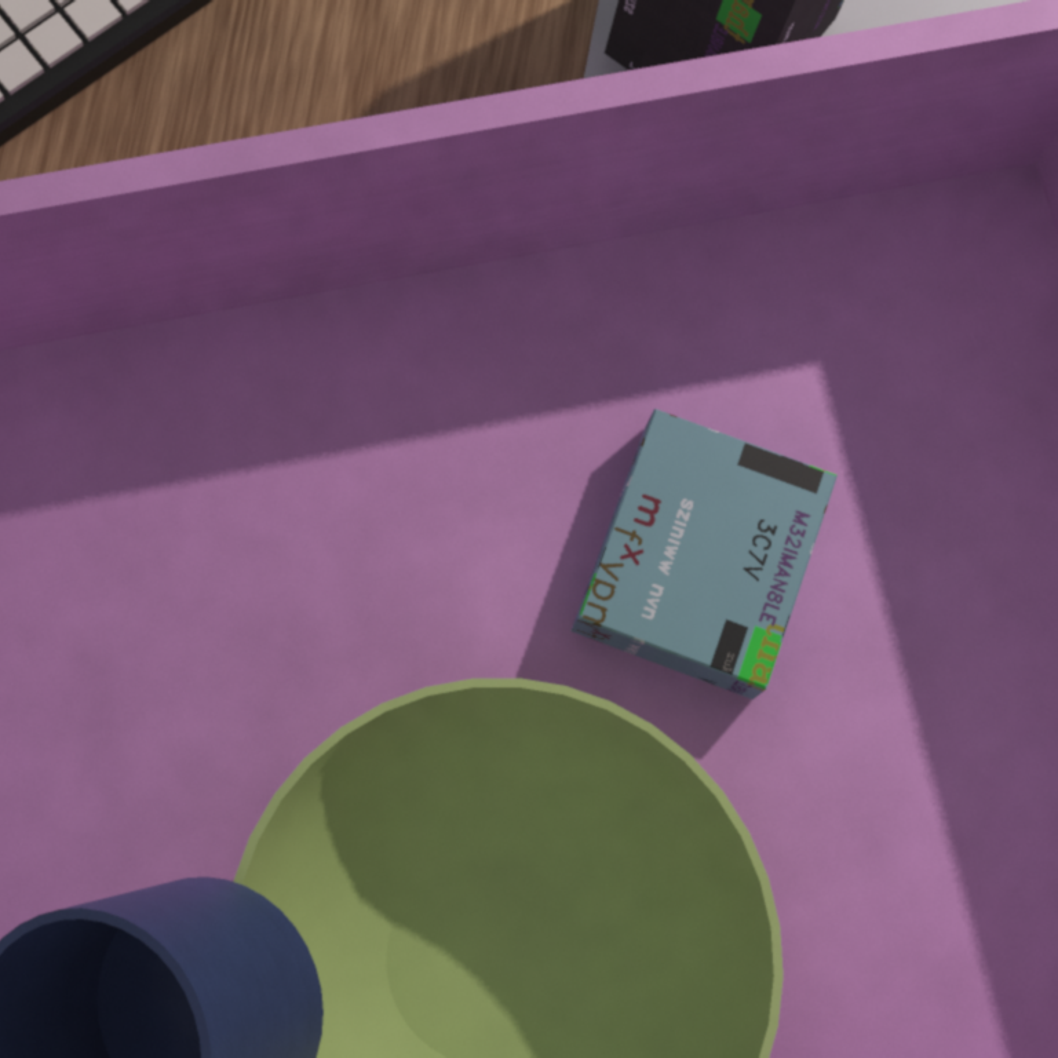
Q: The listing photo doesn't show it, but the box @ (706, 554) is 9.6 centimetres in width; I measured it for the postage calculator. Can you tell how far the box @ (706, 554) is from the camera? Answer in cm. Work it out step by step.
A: Physical size = 9.6 cm (from the question)
Edge pixels: (612, 520), (800, 589)
Apparent size = sqrt((800 - 612)**2 + (589 - 520)**2) = 200 px
Focal length ~ 1900 px
Depth = focal length * physical size / apparent size = 1900 * 9.6 / 200 = 91.2 cm
